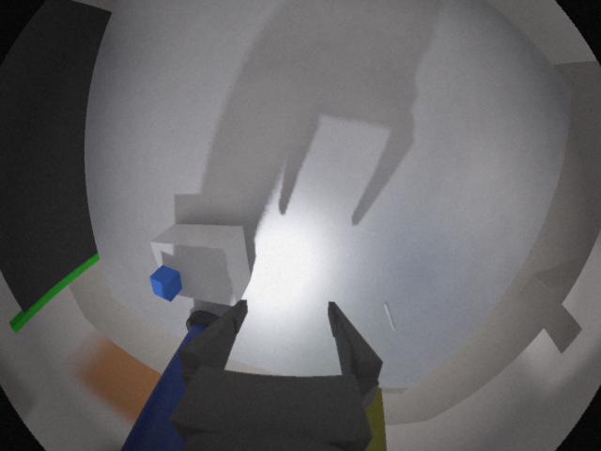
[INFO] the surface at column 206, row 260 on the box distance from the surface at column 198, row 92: 17.5 cm.
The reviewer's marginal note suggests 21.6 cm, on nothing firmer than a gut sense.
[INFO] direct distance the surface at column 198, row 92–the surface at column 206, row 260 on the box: 17.5 cm.
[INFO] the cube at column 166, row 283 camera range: 18.1 cm.
